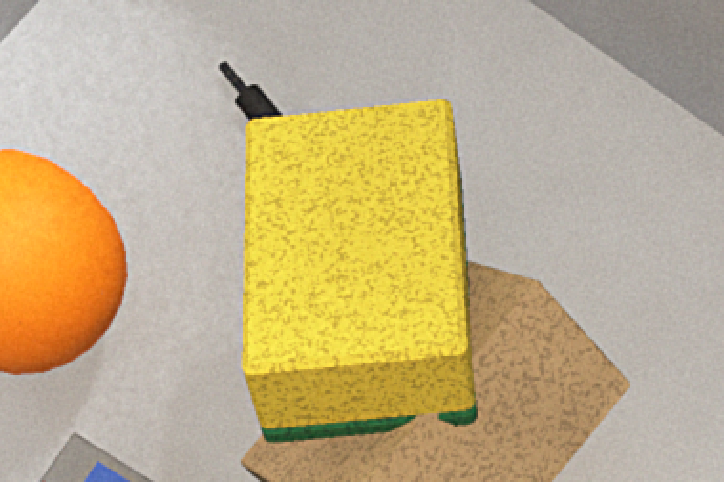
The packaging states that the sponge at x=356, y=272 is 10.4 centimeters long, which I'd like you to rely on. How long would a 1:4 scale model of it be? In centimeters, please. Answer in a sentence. That would be 2.6 centimeters.
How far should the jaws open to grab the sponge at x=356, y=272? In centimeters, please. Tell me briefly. 6.6 centimeters wide.
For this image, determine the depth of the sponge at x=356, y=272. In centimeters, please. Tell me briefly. 58.5 centimeters from the camera.
